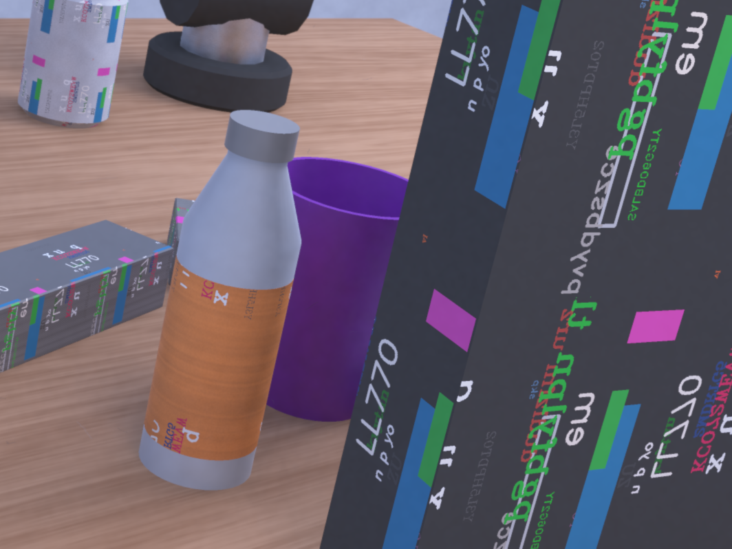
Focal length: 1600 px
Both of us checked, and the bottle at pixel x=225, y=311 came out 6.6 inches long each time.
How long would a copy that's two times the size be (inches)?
13.2 inches
